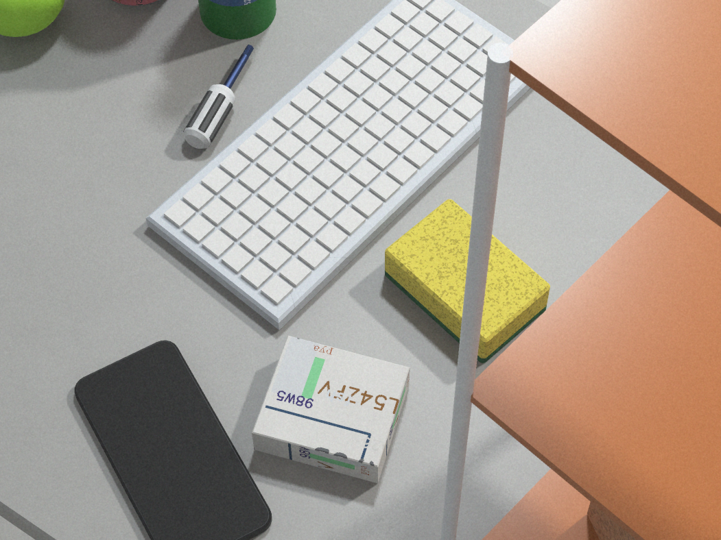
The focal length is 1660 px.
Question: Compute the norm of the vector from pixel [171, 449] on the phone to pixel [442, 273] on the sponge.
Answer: 220 mm

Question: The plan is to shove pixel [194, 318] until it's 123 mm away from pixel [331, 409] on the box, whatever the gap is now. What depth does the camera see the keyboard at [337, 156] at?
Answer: 1213 mm

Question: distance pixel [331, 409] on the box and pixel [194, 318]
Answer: 132 mm

